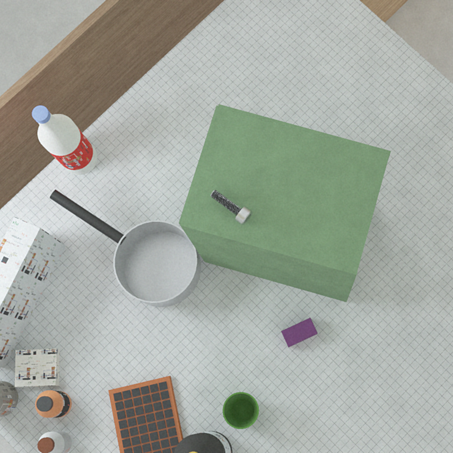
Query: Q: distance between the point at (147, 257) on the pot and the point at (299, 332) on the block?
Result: ~0.36 metres
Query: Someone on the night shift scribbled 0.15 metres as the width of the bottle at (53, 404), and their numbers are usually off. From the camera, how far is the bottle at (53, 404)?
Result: ~1.76 metres
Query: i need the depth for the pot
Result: ~1.91 metres
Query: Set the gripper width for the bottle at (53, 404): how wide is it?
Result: ~0.05 metres
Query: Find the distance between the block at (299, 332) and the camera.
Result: ~1.85 metres
